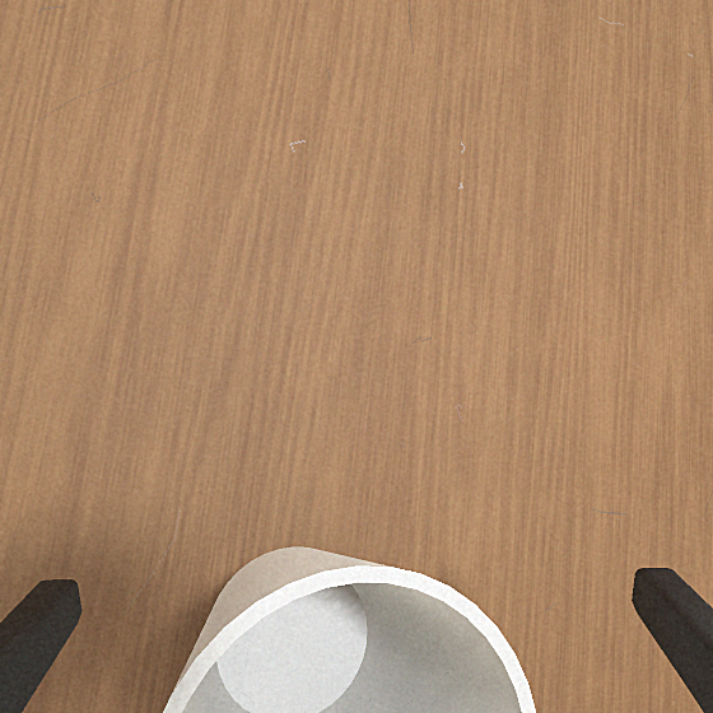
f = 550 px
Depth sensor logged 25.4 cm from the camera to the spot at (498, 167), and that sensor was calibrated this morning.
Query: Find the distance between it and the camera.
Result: 25.4 cm
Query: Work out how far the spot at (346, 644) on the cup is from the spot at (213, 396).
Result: 10.4 cm
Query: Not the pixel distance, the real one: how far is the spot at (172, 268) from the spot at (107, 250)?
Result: 2.4 cm
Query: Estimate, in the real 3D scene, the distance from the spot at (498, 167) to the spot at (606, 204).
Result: 5.9 cm
